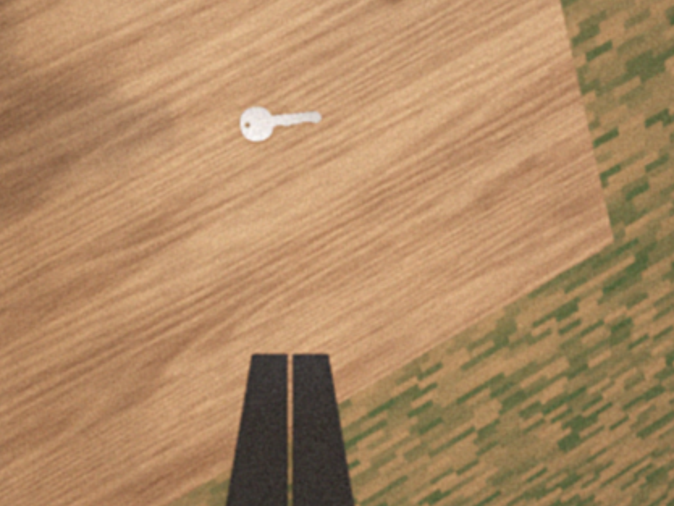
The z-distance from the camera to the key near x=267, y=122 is 28.3 centimetres.
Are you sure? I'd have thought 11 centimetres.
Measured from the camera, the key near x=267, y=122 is 28.3 centimetres away.
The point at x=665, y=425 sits 195.6 centimetres from the camera.
